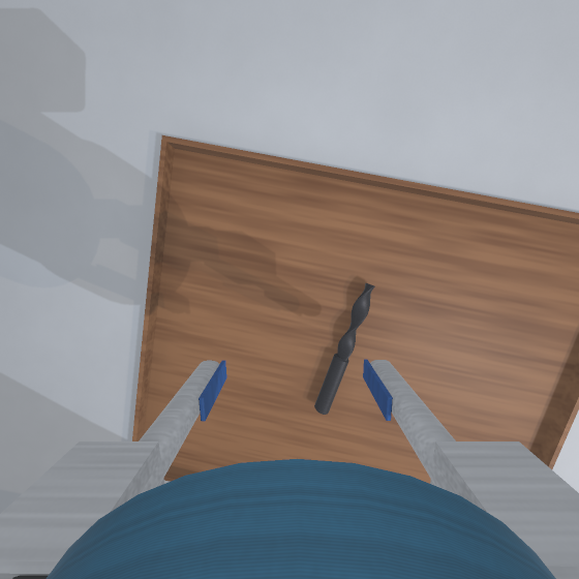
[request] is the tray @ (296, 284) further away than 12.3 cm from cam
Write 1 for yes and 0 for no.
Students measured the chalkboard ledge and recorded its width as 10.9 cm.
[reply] 1
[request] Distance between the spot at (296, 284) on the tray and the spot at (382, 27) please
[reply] 16.4 cm
